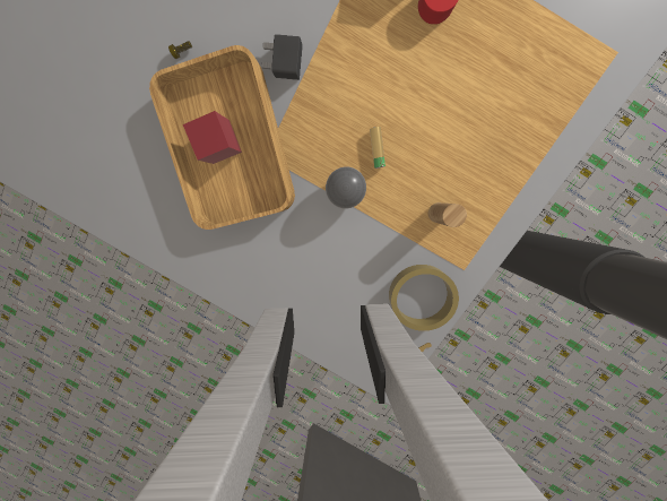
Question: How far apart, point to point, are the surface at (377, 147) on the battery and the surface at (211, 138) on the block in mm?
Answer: Roughly 207 millimetres

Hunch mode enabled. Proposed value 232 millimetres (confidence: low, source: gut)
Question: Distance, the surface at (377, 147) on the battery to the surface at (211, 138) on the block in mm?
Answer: Roughly 207 millimetres

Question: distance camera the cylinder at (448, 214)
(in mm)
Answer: Roughly 341 millimetres

